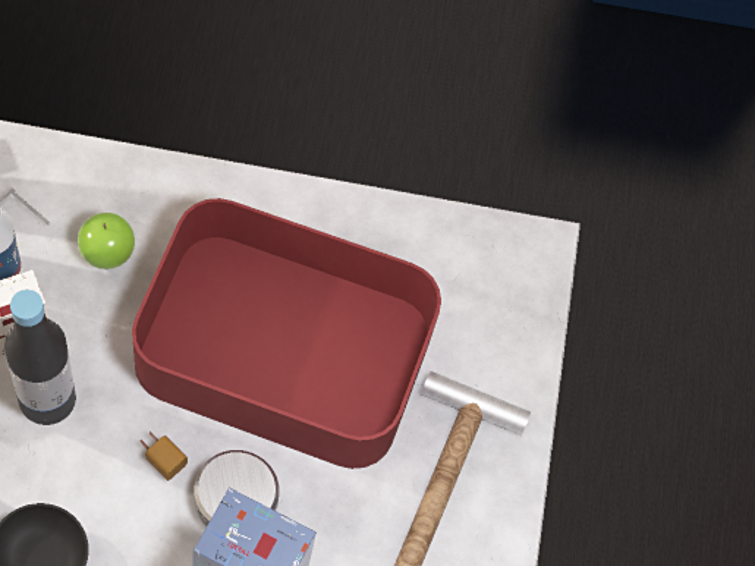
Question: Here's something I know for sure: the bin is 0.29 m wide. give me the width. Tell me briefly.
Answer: 0.29 m wide.

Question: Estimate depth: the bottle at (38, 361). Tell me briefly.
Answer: 1.54 m from the camera.

